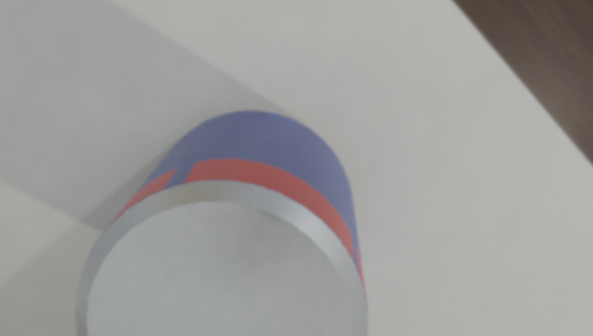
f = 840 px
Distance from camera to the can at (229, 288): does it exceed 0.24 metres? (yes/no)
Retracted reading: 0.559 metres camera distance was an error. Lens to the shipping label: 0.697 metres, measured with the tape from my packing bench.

no

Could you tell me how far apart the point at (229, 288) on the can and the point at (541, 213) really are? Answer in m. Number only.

0.152

